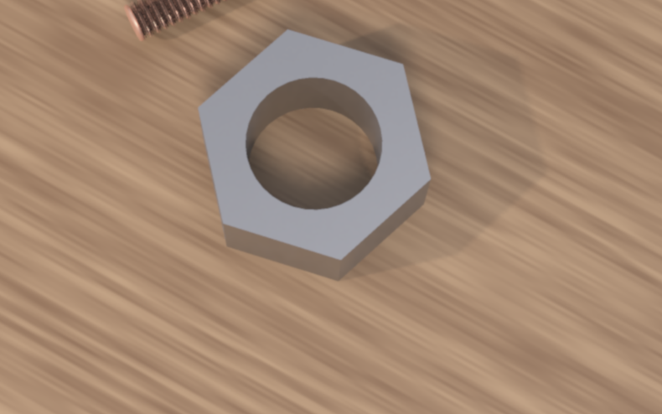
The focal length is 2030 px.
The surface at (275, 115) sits 15 in from the camera.
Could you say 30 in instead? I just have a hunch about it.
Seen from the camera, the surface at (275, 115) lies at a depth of 15 in.
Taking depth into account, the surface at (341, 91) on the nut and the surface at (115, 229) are 2 in apart.
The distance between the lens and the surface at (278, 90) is 15 in.
